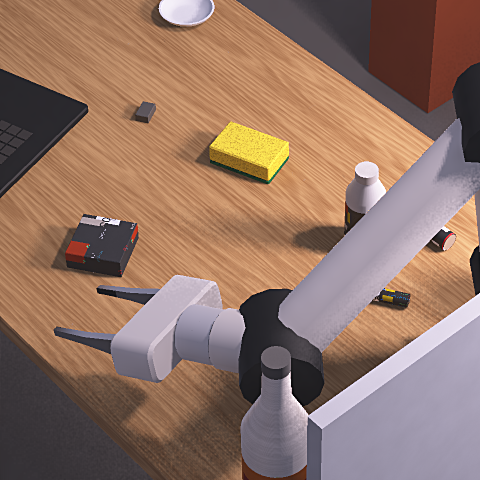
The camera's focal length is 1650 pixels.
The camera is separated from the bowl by 2.52m.
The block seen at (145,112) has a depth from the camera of 2.35m.
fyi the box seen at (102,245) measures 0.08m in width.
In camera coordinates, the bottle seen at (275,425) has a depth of 1.7m.
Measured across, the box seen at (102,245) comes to 0.08m.
